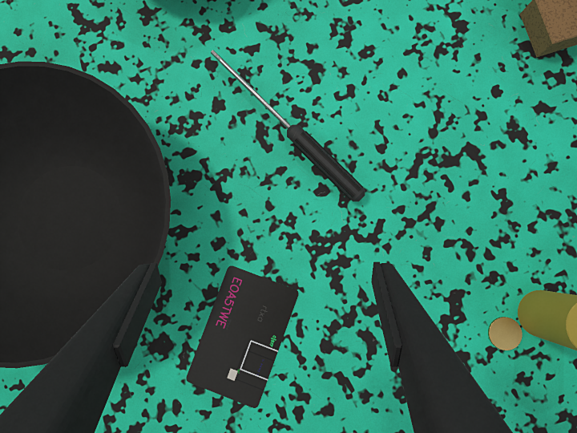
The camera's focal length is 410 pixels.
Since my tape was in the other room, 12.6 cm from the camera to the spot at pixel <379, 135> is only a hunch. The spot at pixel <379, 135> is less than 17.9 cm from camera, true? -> no
